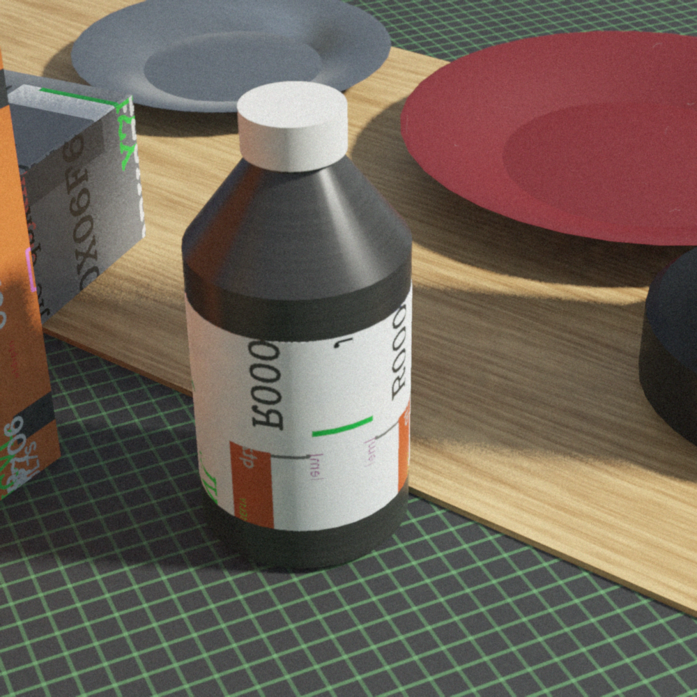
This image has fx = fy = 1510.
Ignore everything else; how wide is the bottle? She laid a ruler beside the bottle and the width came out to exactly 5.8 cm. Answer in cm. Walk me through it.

True size = 5.8 cm (as stated)
No estimate is needed, so the answer is 5.8 cm.
